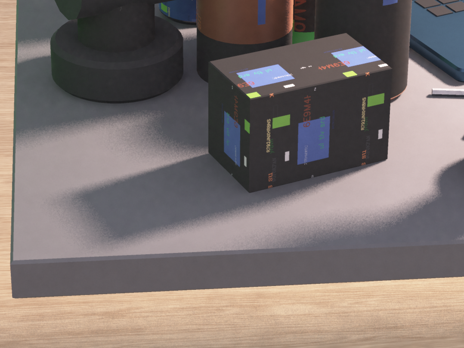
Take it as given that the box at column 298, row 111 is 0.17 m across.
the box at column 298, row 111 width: 0.17 m
